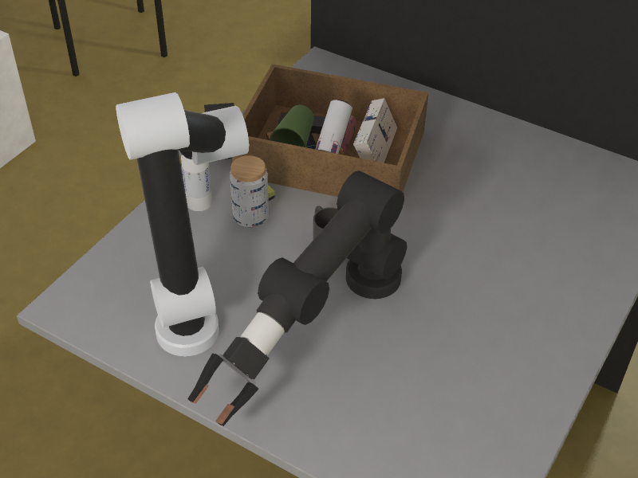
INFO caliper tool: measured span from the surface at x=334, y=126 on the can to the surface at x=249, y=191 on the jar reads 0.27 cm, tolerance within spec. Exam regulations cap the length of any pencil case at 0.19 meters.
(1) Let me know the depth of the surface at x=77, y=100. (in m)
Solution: 3.88 meters
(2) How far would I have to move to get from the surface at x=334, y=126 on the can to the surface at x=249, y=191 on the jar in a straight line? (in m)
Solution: 0.27 cm can't be right. It looks like about 0.27 meters.
